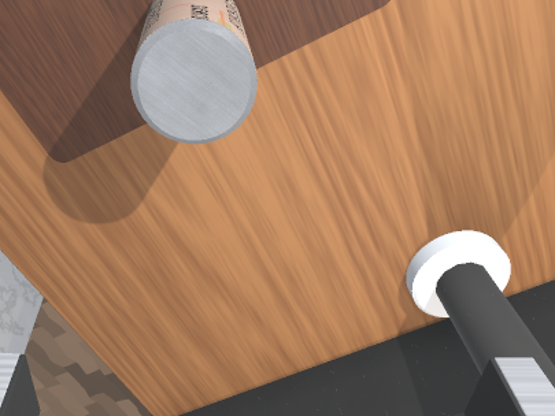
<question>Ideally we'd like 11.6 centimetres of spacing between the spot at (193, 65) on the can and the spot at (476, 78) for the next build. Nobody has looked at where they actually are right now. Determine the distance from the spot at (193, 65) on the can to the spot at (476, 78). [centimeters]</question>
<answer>24.9 cm</answer>
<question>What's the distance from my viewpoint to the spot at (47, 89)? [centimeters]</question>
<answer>39.3 cm</answer>
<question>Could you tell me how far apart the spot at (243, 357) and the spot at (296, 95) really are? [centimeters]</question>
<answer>28.4 cm</answer>
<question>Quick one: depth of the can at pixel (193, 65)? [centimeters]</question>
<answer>27.8 cm</answer>
